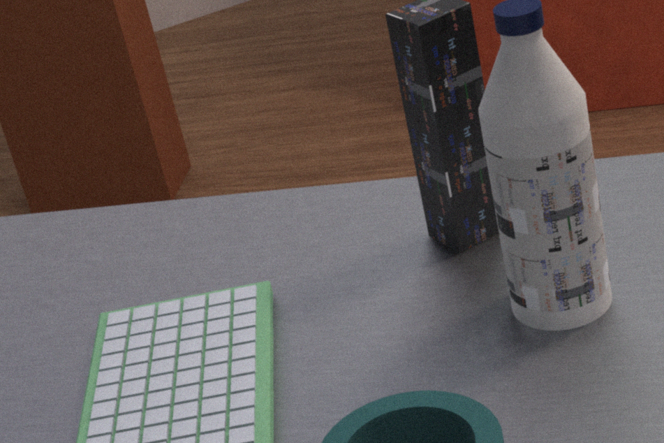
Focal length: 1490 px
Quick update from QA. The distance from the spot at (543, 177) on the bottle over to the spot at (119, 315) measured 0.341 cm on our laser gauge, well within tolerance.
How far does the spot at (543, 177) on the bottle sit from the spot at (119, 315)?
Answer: Roughly 0.341 m. The 0.341 cm figure must have the wrong number or unit.
